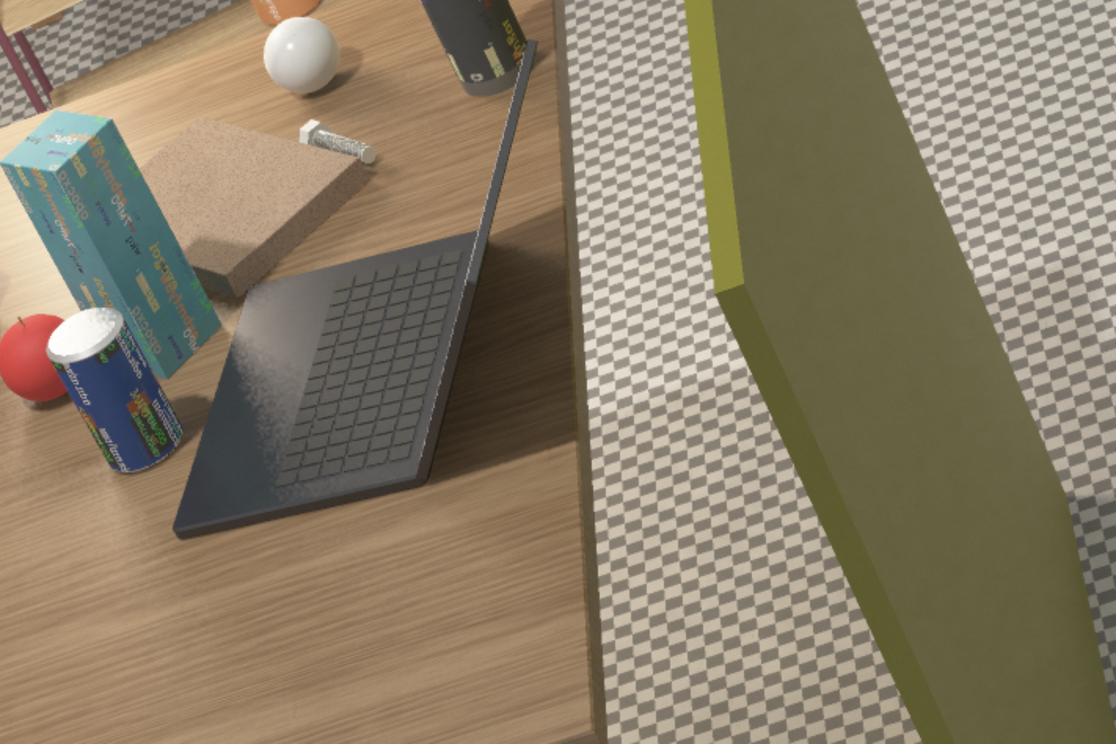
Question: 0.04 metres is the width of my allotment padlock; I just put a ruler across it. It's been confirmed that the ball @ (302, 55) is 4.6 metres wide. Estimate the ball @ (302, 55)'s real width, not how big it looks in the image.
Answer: That 4.6 metres doesn't fit this picture. I'd estimate 0.07 metres.

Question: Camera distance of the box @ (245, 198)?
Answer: 3.77 metres

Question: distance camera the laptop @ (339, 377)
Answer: 3.5 metres

